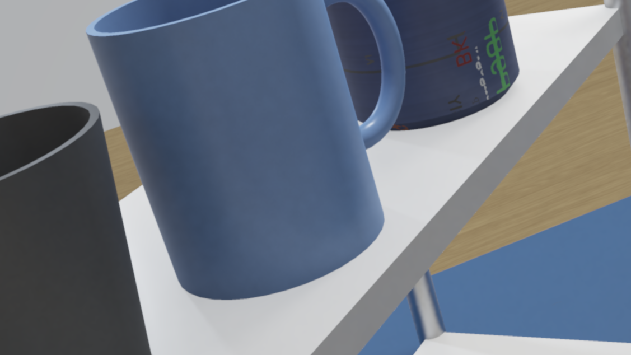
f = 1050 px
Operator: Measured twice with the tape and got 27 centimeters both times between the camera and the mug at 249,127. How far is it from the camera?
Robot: 27 centimeters, as you mentioned.
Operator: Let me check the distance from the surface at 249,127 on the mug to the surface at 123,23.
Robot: Straight line: 6.3 centimeters.
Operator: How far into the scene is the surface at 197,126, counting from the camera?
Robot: That's 27 centimeters.
